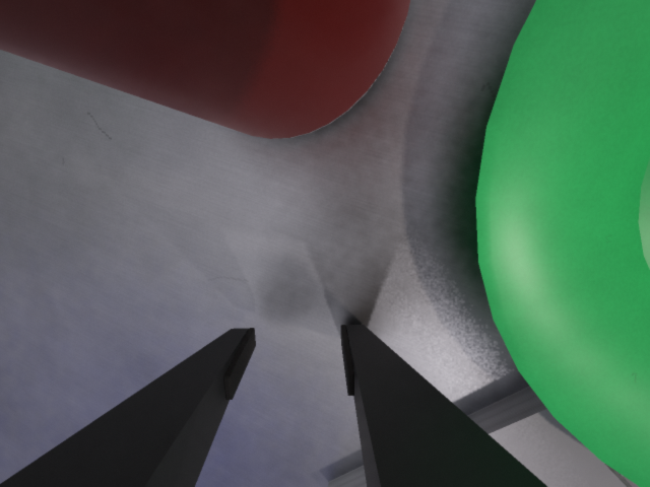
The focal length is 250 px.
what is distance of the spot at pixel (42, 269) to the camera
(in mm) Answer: Estimated at 131 millimetres.
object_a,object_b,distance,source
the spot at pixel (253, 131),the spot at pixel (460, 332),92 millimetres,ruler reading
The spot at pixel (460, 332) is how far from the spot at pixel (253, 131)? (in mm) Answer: I get 92 millimetres.
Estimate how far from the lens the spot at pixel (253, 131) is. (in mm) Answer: It's 71 millimetres away.
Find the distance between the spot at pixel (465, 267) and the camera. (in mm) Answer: The camera is 80 millimetres from the spot at pixel (465, 267).
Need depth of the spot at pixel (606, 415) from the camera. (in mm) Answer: 65 millimetres.
